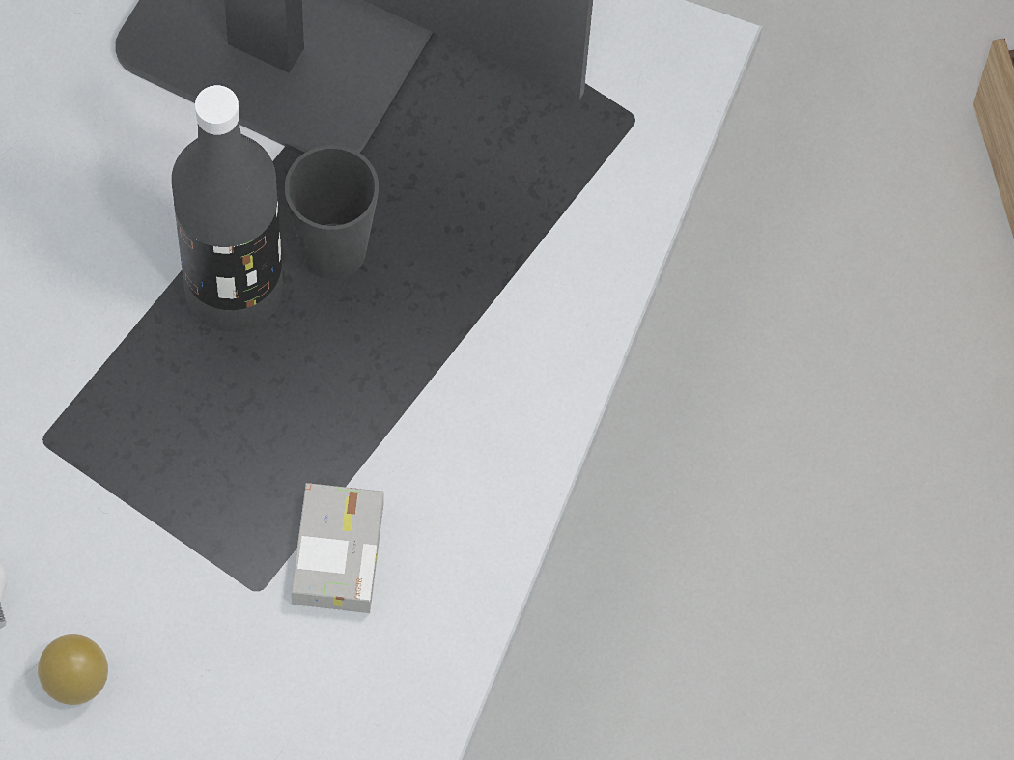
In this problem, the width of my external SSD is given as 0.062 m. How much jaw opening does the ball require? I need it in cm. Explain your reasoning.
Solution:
Depth ~ 272.3 cm
Edge pixels: (38, 669), (107, 669)
Apparent size = 107 - 38 = 69 px
Focal length ~ 3750 px
True size = depth * apparent size / focal length = 272.3 * 69 / 3750 = 5.0 cm
